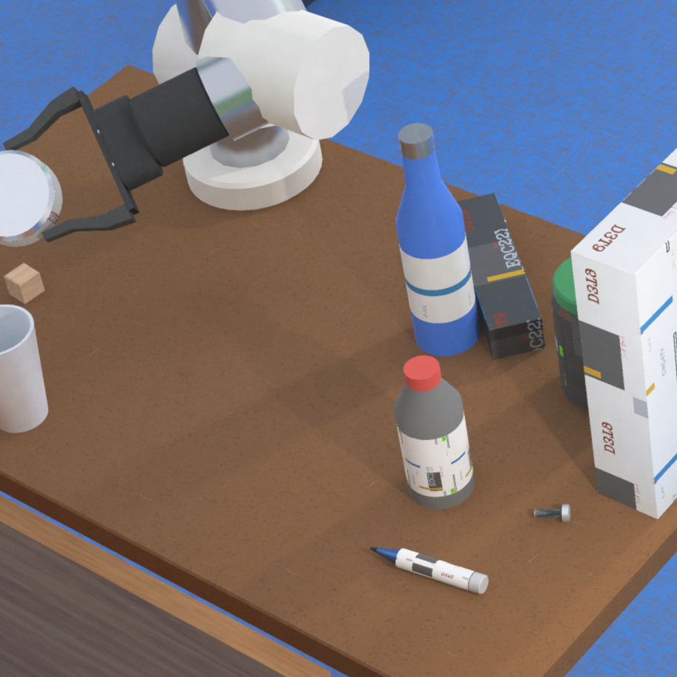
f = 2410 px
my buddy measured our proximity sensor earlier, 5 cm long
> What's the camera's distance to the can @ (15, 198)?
Close to 219 cm.
